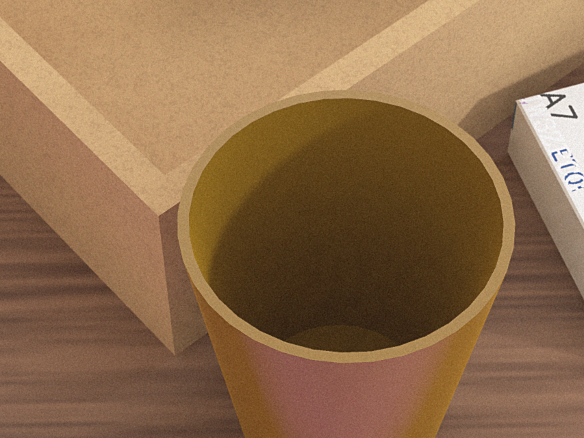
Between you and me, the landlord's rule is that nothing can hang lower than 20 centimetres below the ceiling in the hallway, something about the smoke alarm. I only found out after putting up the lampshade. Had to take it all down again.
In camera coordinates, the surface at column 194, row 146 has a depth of 57.2 centimetres.
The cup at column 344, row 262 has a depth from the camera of 50.6 centimetres.
